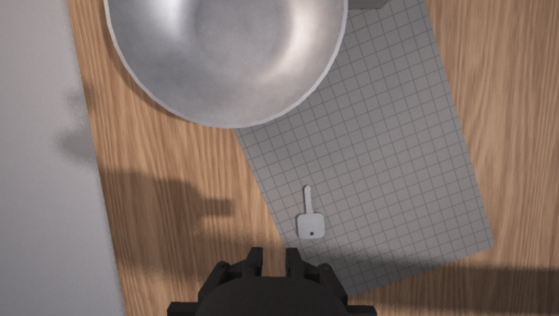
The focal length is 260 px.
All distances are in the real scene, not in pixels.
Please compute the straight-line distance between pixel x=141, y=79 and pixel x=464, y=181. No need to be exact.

The Euclidean distance from pixel x=141, y=79 to pixel x=464, y=181 measures 31 centimetres.

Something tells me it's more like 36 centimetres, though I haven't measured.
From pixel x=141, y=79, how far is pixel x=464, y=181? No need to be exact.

As the crow flies, pixel x=141, y=79 to pixel x=464, y=181 is 31 centimetres.

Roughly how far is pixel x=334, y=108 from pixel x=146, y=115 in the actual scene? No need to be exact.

Measured point to point, pixel x=334, y=108 and pixel x=146, y=115 are 18 centimetres apart.

